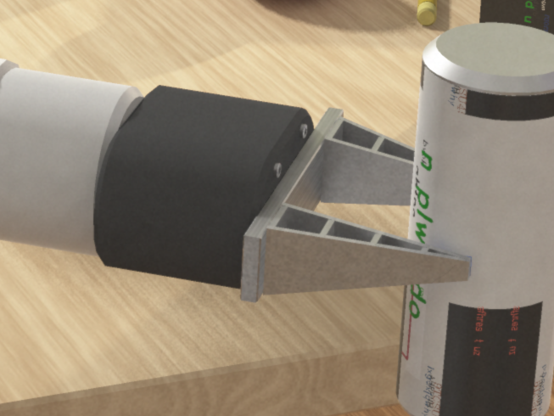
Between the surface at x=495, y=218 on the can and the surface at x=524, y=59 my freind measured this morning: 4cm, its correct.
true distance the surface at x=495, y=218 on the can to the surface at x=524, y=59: 4cm
